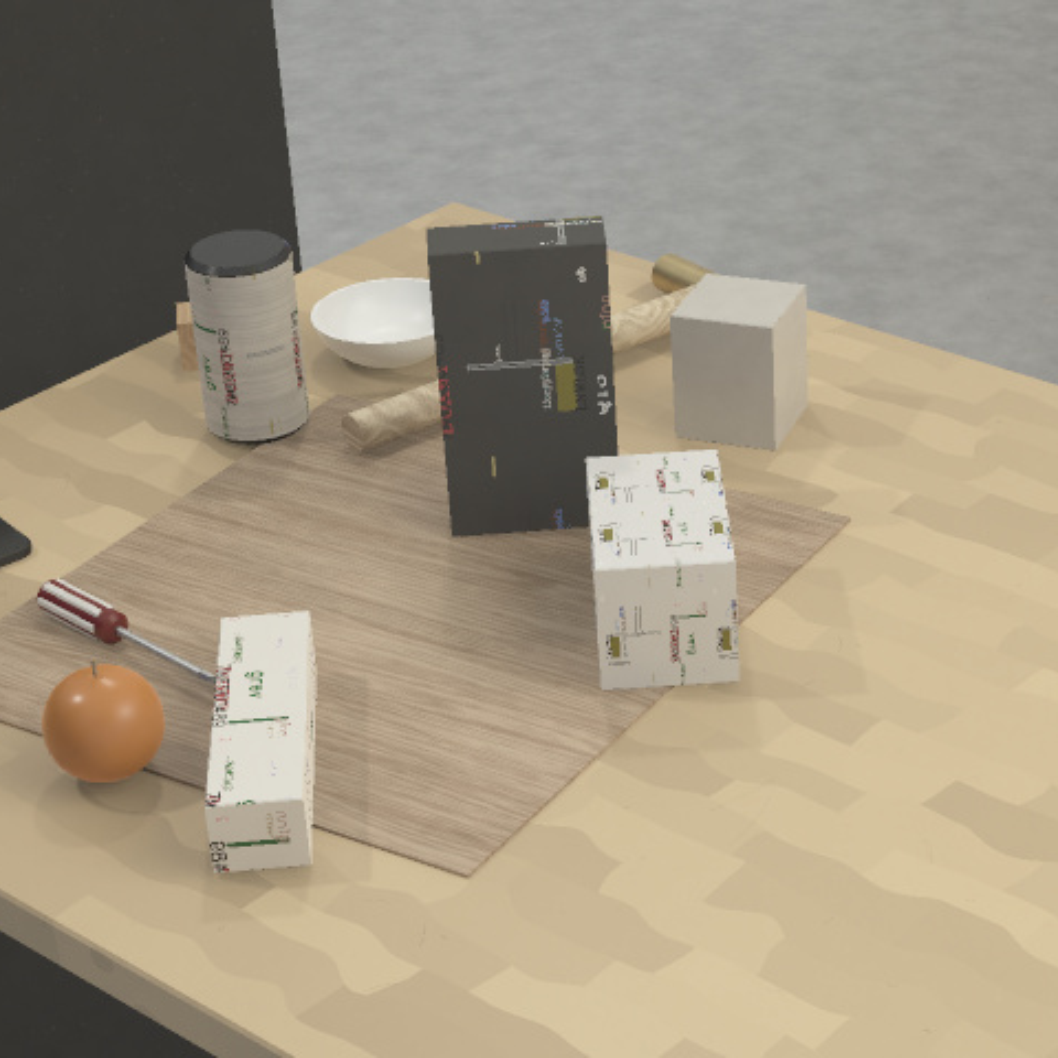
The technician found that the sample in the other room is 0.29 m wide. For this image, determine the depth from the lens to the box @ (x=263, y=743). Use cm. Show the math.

True size ≈ 5.3 cm
Opposite edges: (209, 740), (313, 743)
Size in the image = √((313 - 209)² + (743 - 740)²) = 104 px
Focal length ≈ 2850 px
Distance from the camera = focal length × true size / size in the image = 2850 × 5.3 / 104 = 145.2 cm
